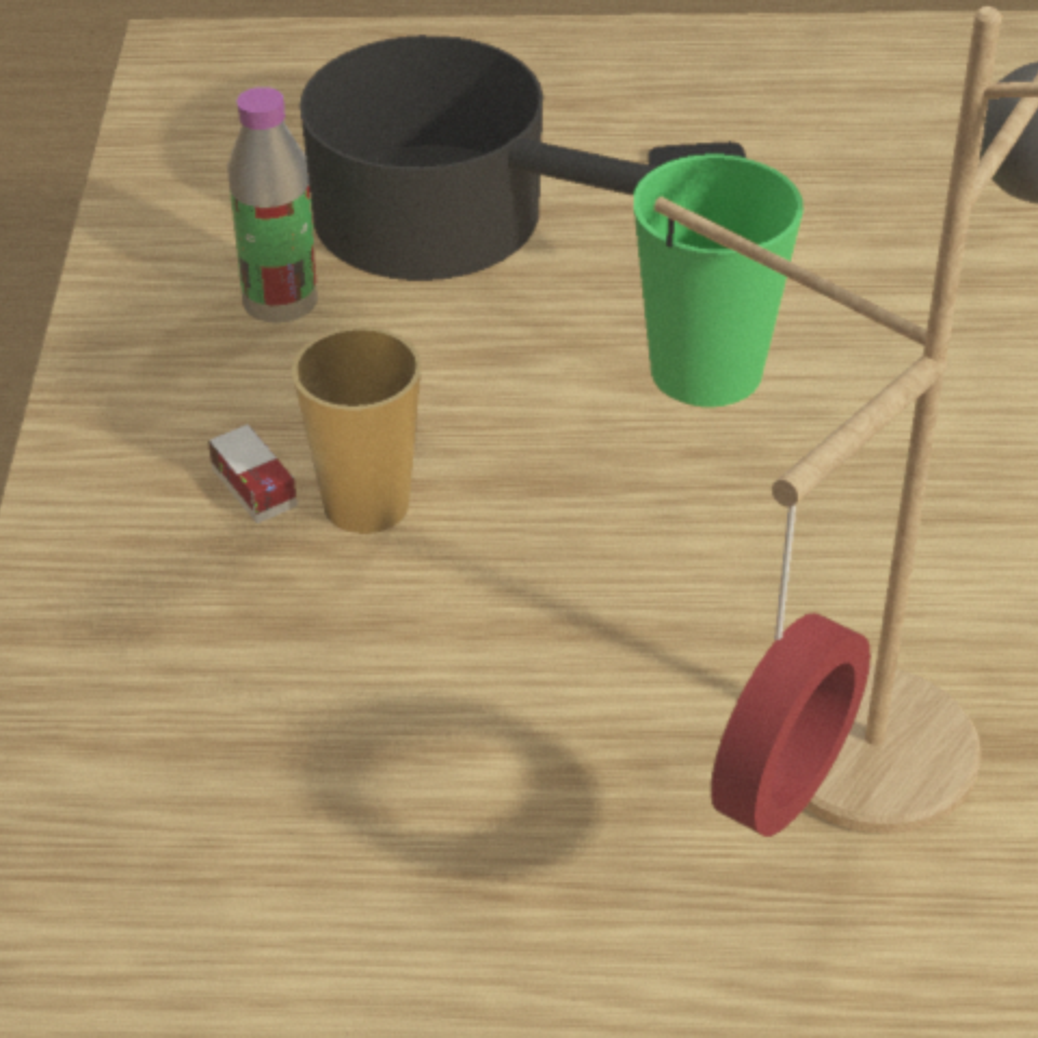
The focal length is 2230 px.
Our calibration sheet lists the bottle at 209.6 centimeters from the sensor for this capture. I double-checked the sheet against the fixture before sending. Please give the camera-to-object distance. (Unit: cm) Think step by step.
Depth ≈ 209.6 cm (as stated)
No estimate is needed, so the answer is 209.6 cm.
